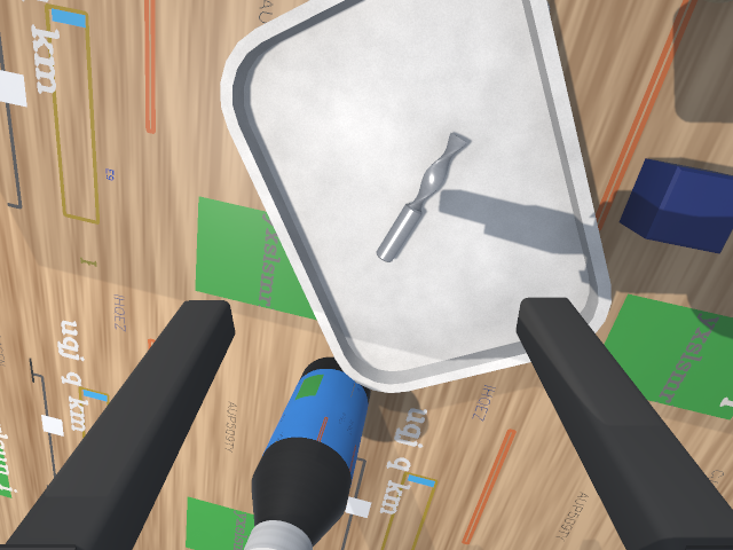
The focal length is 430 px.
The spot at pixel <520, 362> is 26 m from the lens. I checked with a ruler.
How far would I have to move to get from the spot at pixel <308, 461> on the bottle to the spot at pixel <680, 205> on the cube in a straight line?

21.7 cm.

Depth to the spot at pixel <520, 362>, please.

It looks closer to 26.2 cm, so I'd double-check that 26 m.

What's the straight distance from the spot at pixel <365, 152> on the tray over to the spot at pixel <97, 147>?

17.1 cm.

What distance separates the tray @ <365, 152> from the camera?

24.4 cm.

